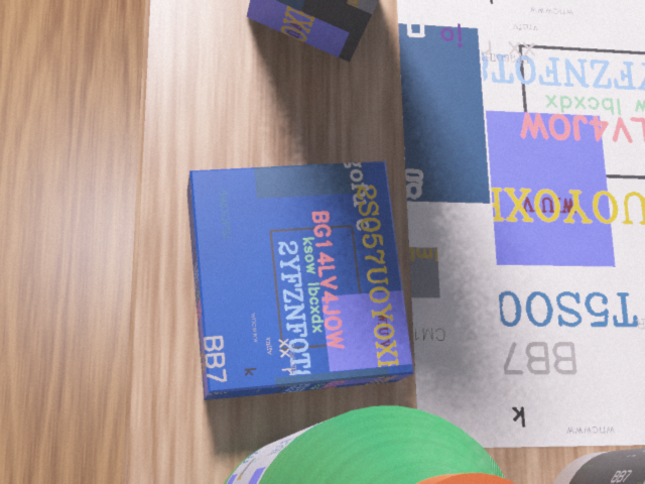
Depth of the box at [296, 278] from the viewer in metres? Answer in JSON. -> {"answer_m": 0.343}
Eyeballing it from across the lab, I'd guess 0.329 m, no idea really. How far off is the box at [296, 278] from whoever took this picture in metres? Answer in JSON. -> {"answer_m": 0.343}
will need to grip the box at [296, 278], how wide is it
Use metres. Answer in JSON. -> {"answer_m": 0.073}
